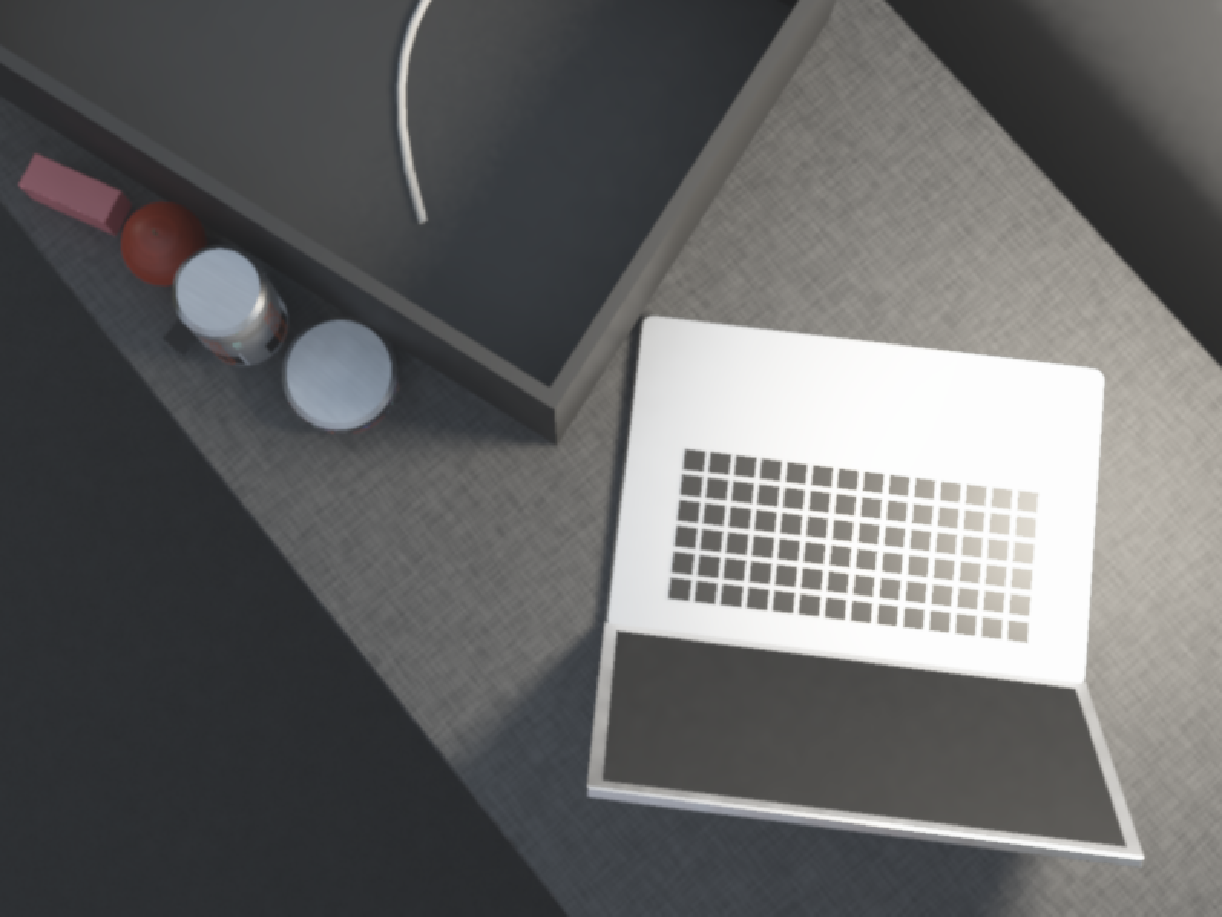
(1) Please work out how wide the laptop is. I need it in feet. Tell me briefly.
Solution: It's about 1.1 feet across.
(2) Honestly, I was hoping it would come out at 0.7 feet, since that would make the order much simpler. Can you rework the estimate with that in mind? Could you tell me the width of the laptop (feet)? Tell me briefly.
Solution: 1.1 feet, roughly.
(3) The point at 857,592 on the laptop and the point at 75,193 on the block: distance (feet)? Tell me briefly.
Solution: About 2.1 feet, straight-line.
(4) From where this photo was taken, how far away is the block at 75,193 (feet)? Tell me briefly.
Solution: Roughly 5.1 feet from the viewpoint.
